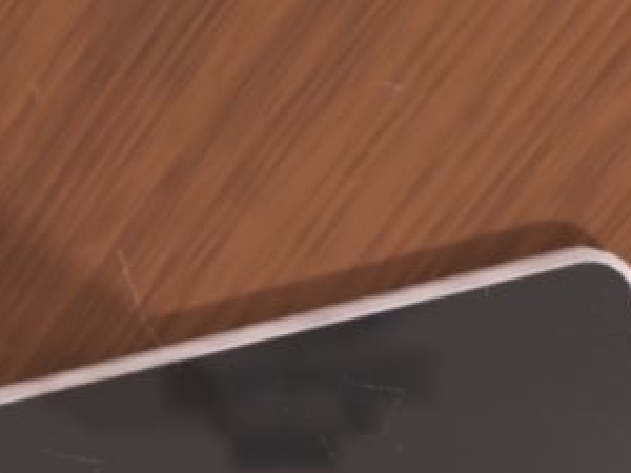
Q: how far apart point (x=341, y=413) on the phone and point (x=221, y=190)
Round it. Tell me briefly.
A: I'd say 2 in.
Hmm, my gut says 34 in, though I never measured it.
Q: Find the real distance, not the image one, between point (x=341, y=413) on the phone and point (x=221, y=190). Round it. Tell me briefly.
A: Approximately 2 in.
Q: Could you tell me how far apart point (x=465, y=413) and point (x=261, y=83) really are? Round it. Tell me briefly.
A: Approximately 3 in.
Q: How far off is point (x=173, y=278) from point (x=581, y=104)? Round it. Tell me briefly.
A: Looks like 3 in.
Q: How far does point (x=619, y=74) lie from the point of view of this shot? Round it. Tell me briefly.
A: 6 in from the camera.
